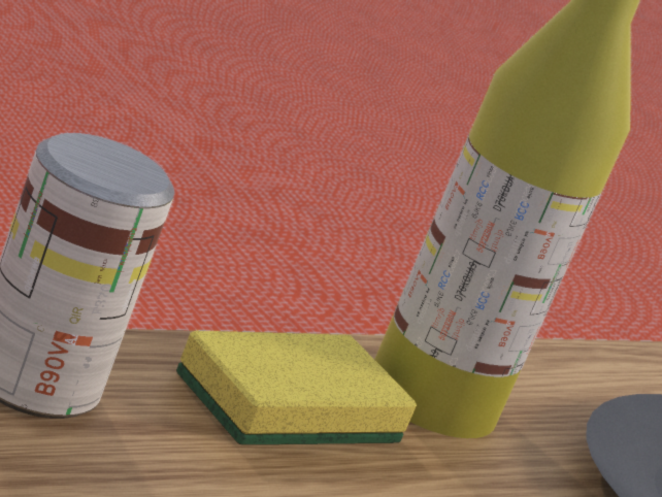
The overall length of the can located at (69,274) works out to 0.133 metres.
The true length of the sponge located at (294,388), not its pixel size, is 0.115 metres.
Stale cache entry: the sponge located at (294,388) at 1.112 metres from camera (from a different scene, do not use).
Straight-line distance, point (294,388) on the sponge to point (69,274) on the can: 0.152 metres.
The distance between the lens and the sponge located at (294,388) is 1.101 metres.
